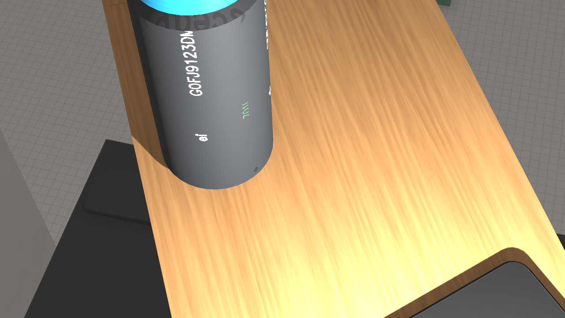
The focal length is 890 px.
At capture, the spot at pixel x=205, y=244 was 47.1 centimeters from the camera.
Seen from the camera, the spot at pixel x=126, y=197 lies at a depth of 111.1 centimeters.
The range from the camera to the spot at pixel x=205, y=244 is 47.1 centimeters.
